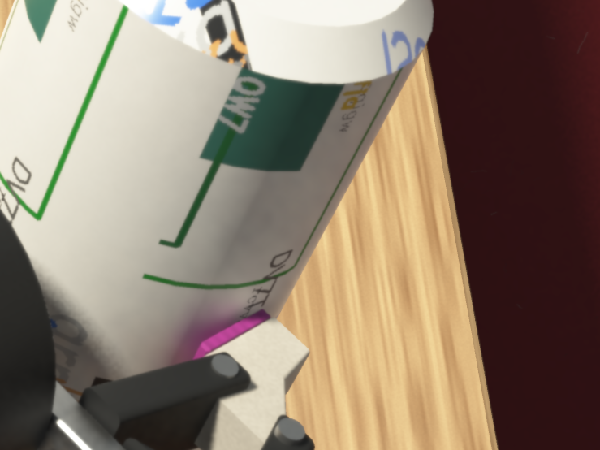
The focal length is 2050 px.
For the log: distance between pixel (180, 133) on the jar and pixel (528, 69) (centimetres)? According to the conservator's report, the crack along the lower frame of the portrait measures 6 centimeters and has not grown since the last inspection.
106.6 centimeters.

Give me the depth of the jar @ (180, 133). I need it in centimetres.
30.8 centimeters.

